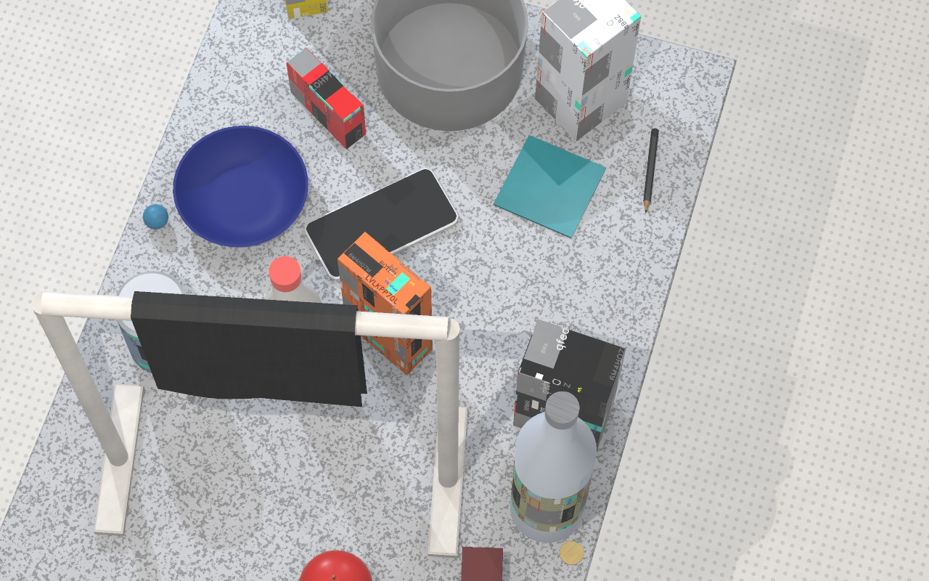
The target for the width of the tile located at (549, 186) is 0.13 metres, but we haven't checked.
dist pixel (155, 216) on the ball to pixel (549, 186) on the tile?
0.43 metres
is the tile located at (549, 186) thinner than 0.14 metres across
yep
